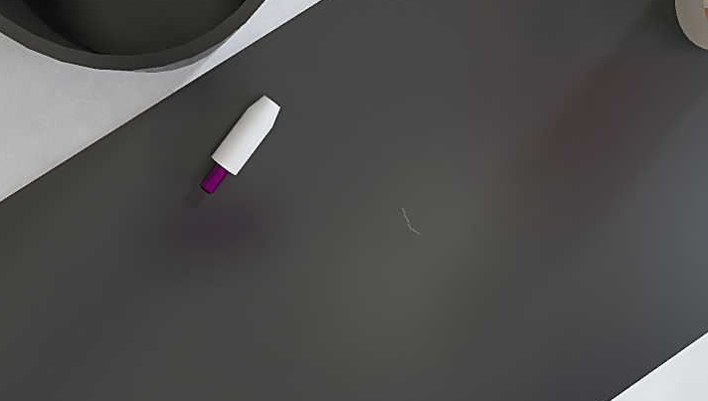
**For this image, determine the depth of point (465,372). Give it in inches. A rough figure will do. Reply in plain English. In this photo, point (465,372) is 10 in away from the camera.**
It's 10 in, as stated.

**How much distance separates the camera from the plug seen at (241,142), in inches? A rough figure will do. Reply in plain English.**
The camera is 8 in from the plug seen at (241,142).

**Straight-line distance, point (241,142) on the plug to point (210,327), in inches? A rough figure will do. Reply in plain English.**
I get 3 in.

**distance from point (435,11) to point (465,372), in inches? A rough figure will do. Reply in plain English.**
5 in

